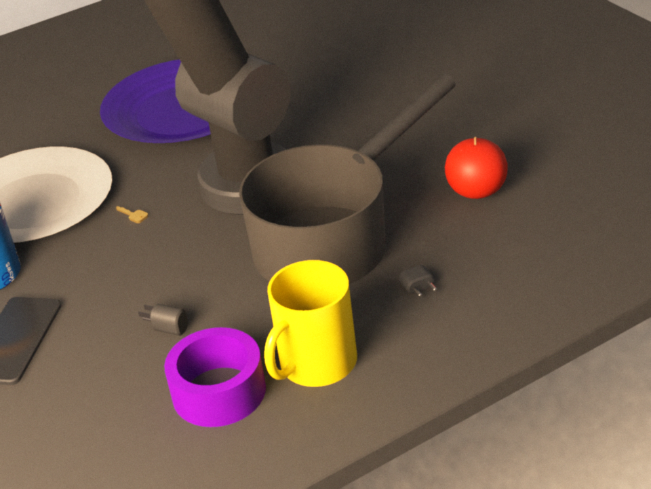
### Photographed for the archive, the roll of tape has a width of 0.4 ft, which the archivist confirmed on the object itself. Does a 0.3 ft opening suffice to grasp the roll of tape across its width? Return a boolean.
false

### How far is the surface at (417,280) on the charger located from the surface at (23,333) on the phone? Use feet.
~1.9 ft

